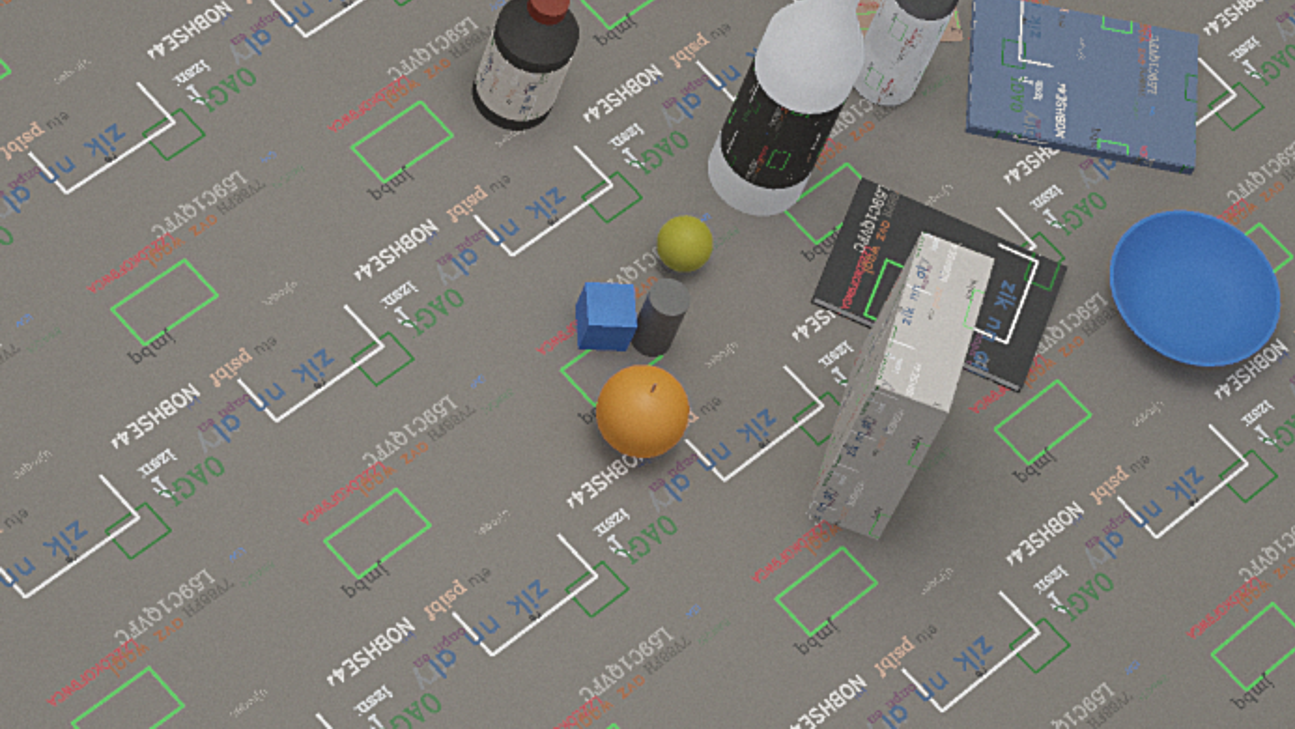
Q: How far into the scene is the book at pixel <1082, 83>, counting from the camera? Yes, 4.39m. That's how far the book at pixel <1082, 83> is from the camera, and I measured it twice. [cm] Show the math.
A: Depth ≈ 439.0 cm (from the question)
So the depth is 439.0 cm.
